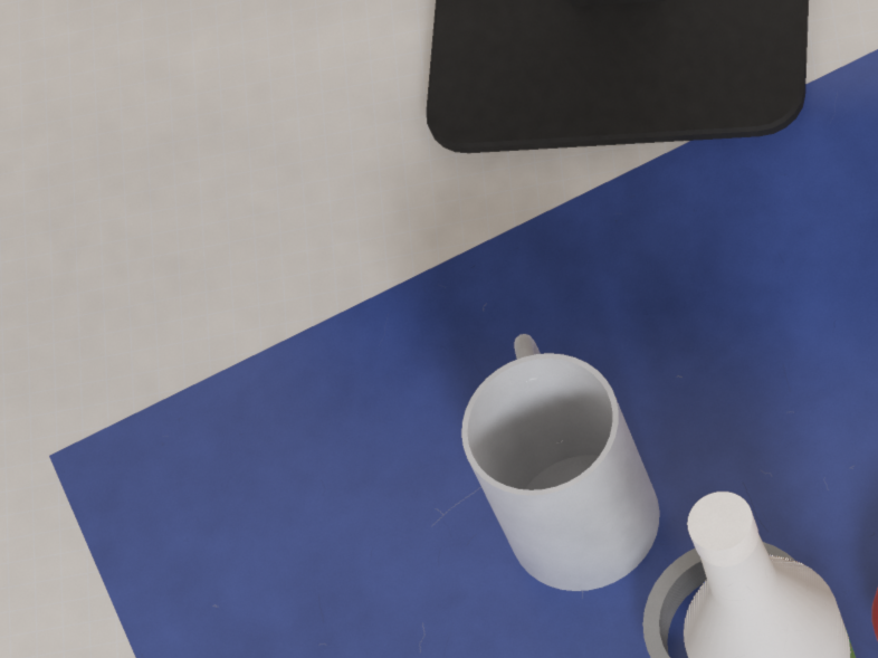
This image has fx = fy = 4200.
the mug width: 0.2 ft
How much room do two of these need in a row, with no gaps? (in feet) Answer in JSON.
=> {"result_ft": 0.4}
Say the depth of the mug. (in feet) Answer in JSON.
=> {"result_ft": 5.6}
